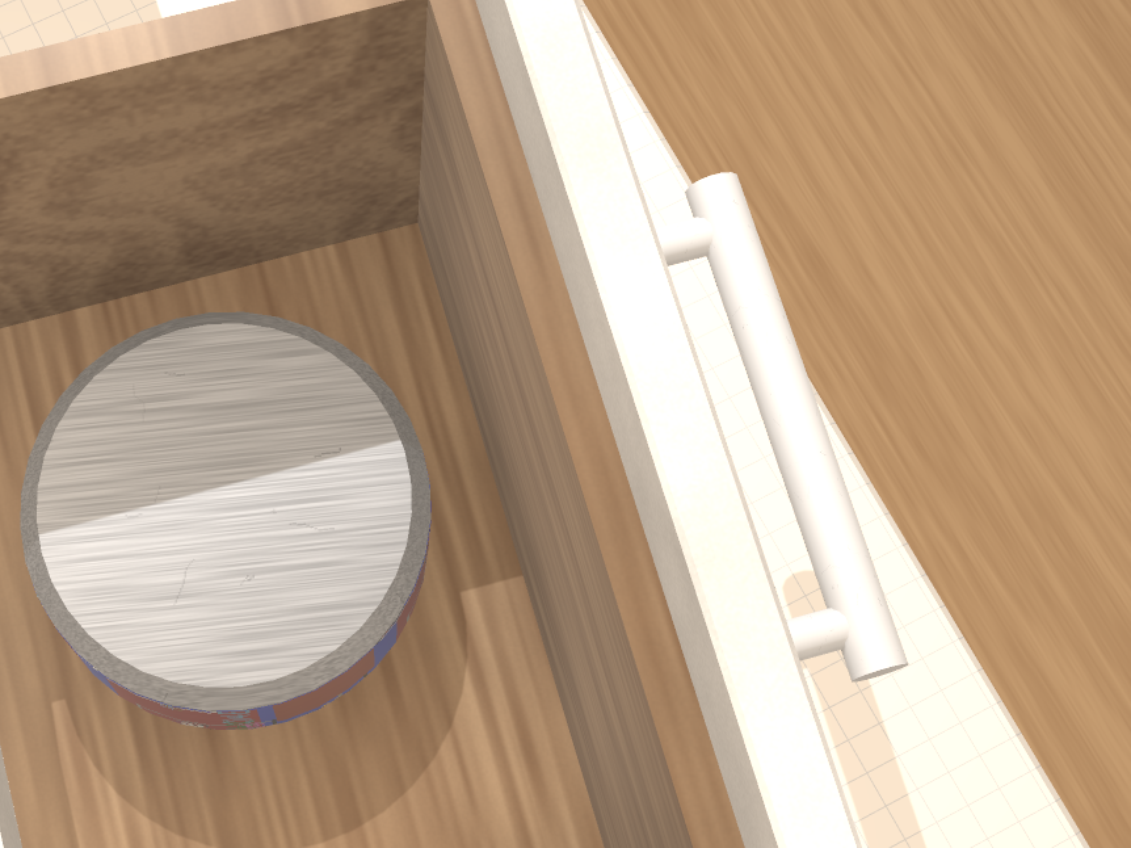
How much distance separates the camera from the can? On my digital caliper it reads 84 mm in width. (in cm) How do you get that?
Real size = 8.4 cm (your figure)
Edges: (21, 521), (431, 521)
Apparent size = 431 - 21 = 410 px
Focal length ≈ 2090 px
Depth = focal length × real size / apparent size = 2090 × 8.4 / 410 = 42.8 cm
